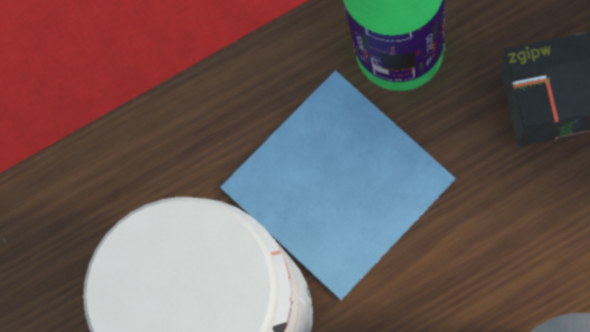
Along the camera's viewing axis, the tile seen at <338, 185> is 0.59 metres out.
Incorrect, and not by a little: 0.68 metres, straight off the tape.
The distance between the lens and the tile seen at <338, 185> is 0.68 metres.
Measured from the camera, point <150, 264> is 0.55 metres away.
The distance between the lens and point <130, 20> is 1.8 metres.
